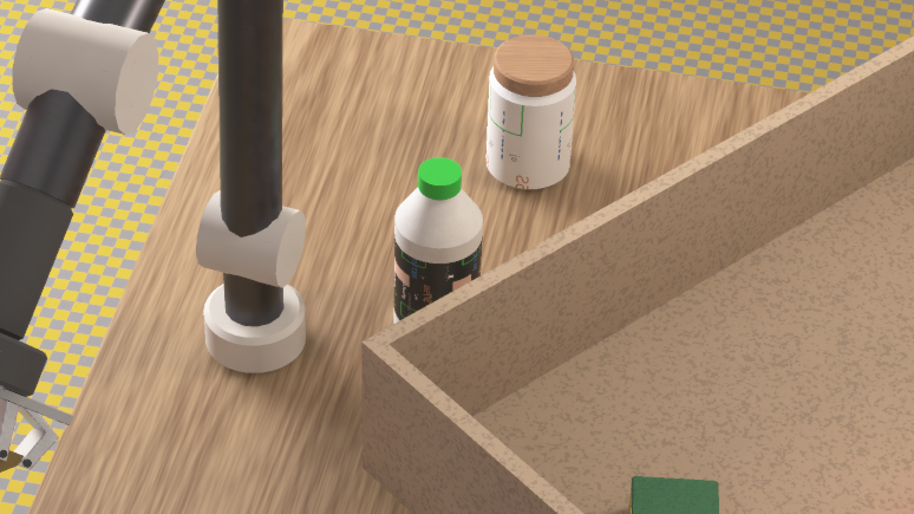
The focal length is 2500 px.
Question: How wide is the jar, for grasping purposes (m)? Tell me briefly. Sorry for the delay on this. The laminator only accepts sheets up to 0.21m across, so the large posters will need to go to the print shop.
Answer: Around 0.06m across.

